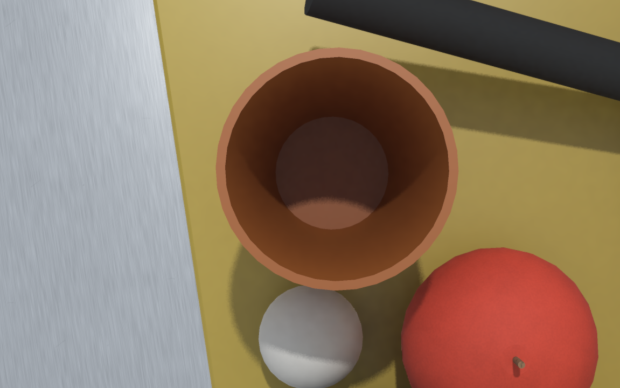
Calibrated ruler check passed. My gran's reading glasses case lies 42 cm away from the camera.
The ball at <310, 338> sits 39.2 cm from the camera.
